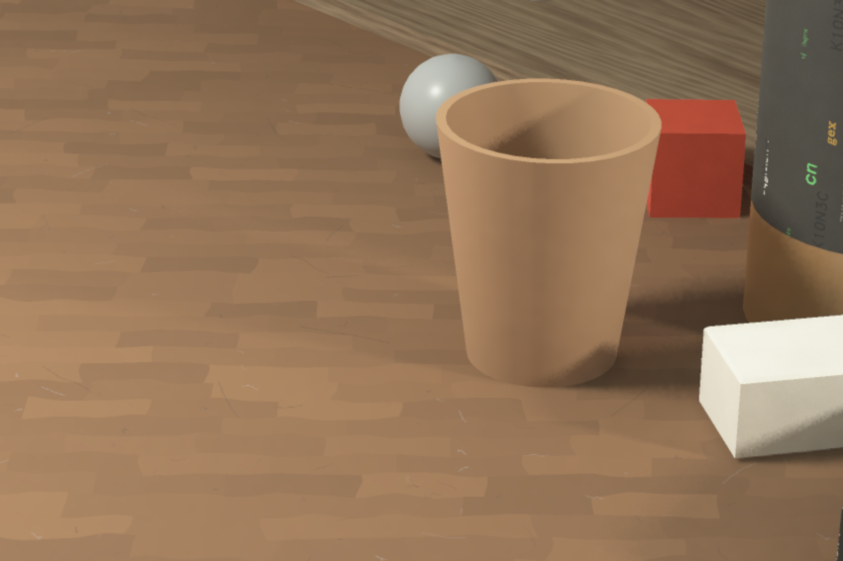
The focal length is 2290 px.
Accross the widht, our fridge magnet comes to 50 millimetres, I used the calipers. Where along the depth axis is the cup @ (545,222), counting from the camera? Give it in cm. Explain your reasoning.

Actual size ≈ 5.8 cm
Endpoints: (448, 214), (636, 249)
Apparent size = √((636 - 448)² + (249 - 214)²) = 191 px
Distance = focal length × actual size / apparent size = 2290 × 5.8 / 191 = 69.5 cm
